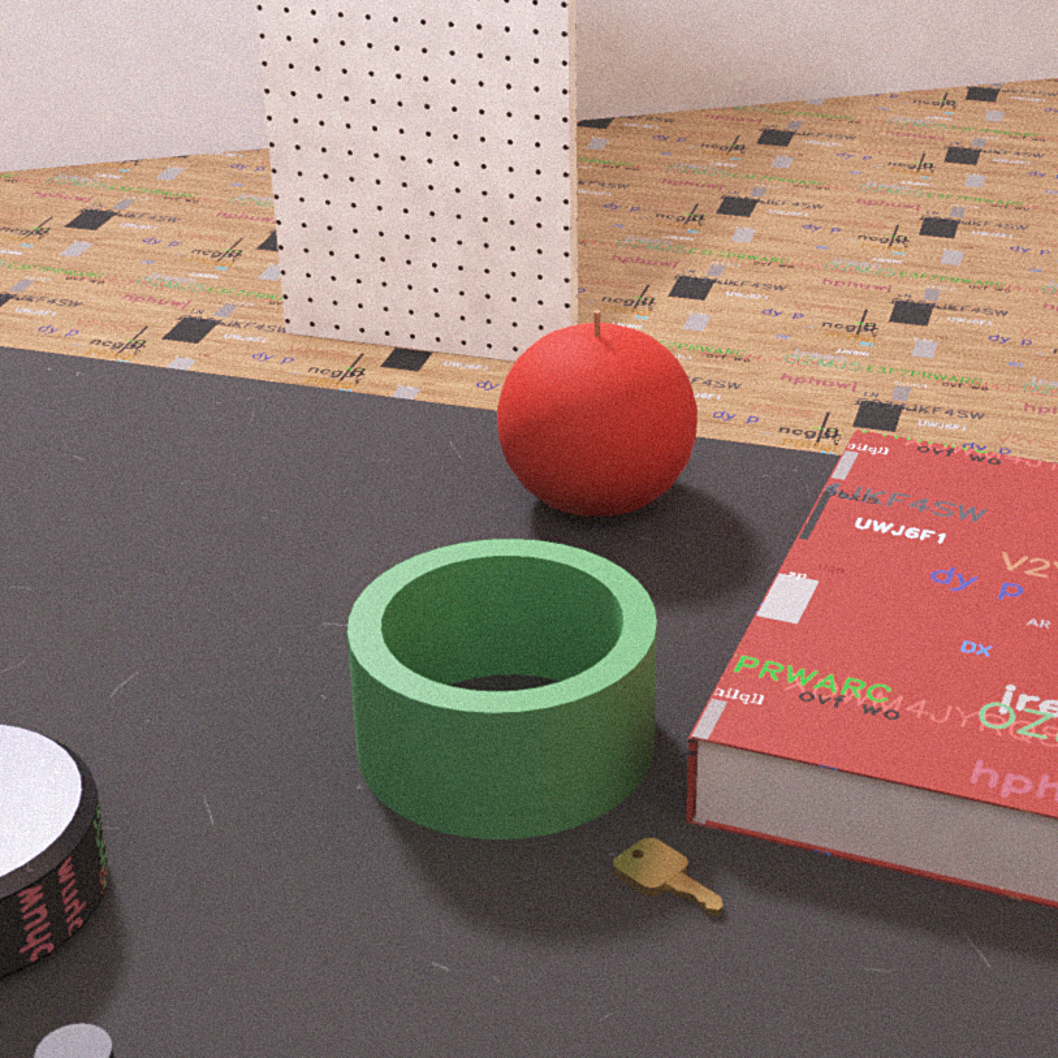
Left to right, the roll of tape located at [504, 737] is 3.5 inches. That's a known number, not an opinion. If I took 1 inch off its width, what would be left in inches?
2.5 inches

